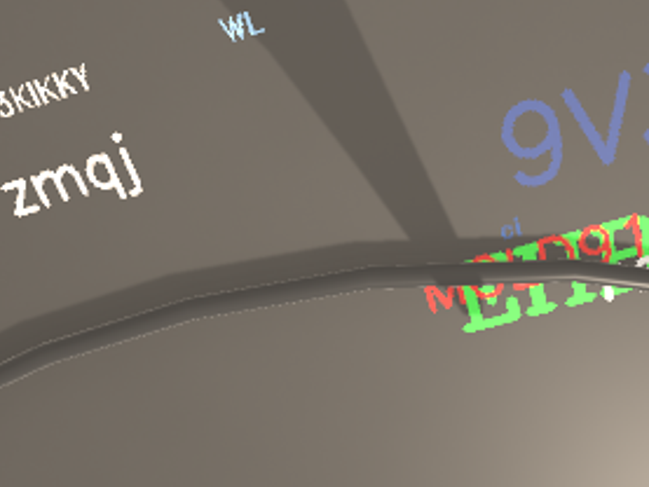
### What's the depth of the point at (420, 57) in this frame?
Measured from the camera, the point at (420, 57) is 11.5cm away.

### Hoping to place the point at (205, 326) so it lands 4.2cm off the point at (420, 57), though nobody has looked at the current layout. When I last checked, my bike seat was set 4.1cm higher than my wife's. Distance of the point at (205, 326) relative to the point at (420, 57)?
The segment joining the point at (420, 57) and the point at (205, 326) has a length of 6.2cm.

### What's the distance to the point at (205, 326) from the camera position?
The distance between the lens and the point at (205, 326) is 13.4cm.

